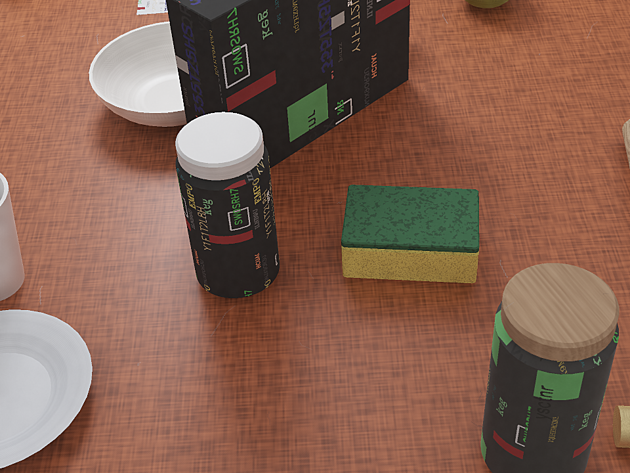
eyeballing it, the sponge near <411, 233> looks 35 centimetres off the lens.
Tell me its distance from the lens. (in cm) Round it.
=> 75
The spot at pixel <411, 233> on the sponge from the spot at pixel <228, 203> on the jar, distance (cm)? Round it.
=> 15
